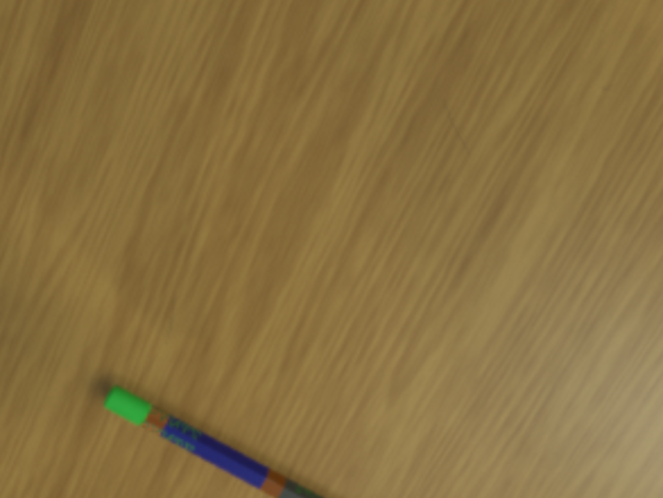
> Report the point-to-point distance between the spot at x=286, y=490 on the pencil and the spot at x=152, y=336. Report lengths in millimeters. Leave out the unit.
62
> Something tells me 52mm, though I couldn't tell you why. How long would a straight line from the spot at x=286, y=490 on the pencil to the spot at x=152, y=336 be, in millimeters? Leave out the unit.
62
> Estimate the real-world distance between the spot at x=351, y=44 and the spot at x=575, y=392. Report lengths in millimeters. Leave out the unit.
122
